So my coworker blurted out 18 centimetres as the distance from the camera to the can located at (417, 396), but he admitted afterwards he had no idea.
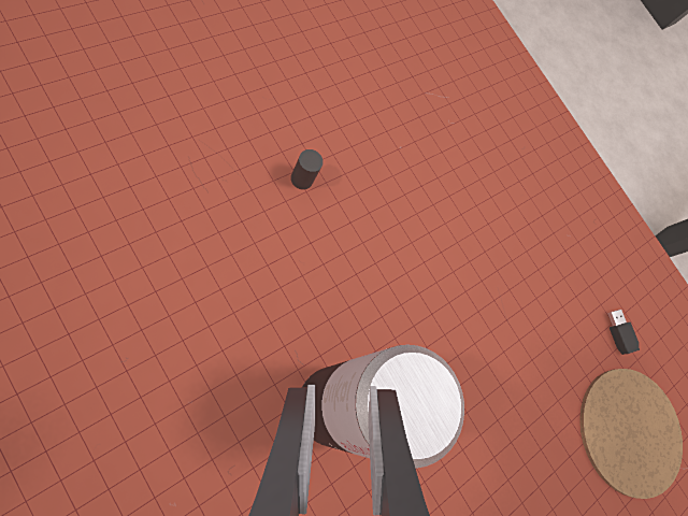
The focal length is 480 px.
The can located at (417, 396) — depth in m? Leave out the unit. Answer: 0.214
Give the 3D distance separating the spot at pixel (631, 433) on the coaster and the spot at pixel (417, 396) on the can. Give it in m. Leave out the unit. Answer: 0.285
